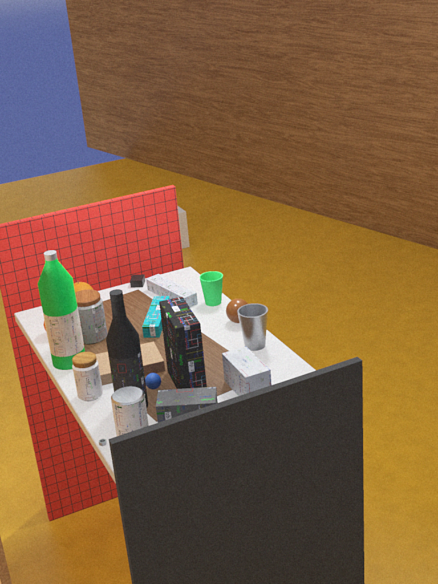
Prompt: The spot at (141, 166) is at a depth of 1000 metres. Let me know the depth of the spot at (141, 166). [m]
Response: Roughly 6.69 metres. The 1000 metres figure must have the wrong number or unit.

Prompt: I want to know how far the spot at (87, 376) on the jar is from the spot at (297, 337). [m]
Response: roughly 2.09 metres

